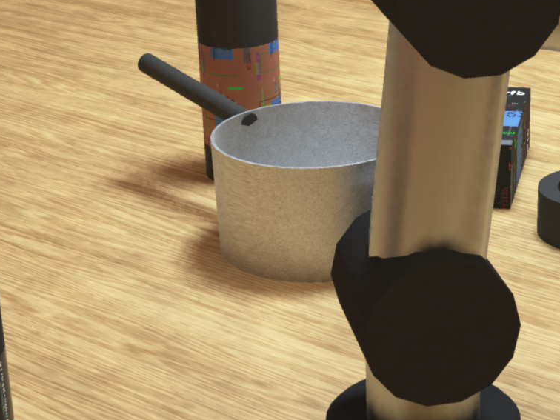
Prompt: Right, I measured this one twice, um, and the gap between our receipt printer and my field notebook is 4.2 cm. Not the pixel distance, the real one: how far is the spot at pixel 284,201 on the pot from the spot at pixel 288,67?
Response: Around 71.4 cm.

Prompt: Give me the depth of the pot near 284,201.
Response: The camera is 137.8 cm from the pot near 284,201.

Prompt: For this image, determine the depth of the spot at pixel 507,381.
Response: Looks like 121.3 cm.

